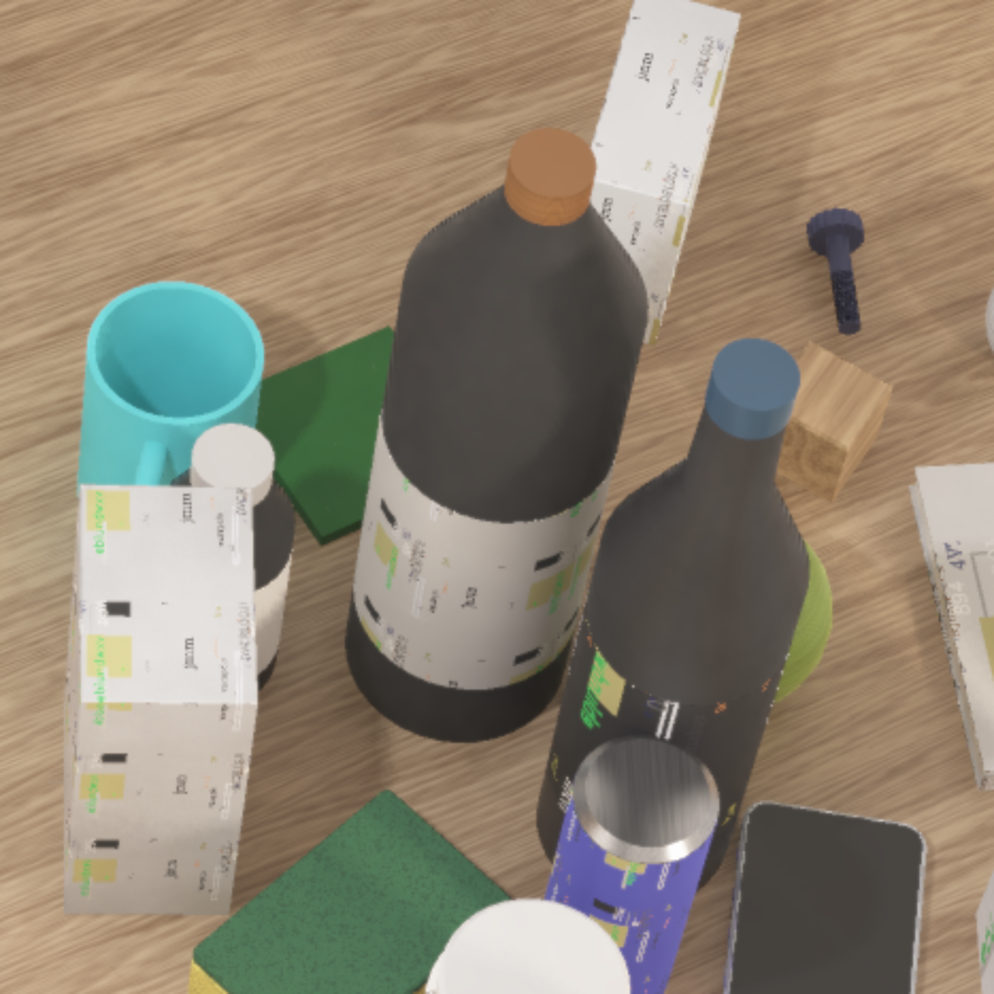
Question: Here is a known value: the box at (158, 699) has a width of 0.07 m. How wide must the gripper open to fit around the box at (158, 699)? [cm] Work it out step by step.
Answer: Actual size ≈ 7.0 cm (given)
There's nothing to calculate: the width is 7.0 cm.
